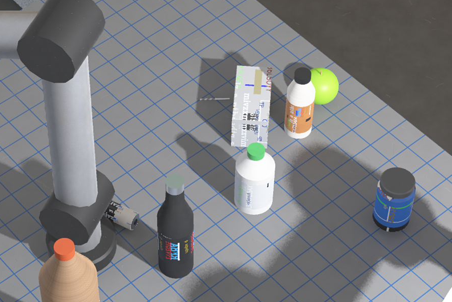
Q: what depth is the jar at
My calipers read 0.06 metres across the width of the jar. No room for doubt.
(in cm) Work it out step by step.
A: Actual size = 6.0 cm (your figure)
Endpoints: (375, 196), (412, 202)
Apparent size = √((412 − 375)² + (202 − 196)²) = 37 px
Focal length ≈ 1340 px
Depth = focal length × actual size / apparent size = 1340 × 6.0 / 37 = 217.3 cm
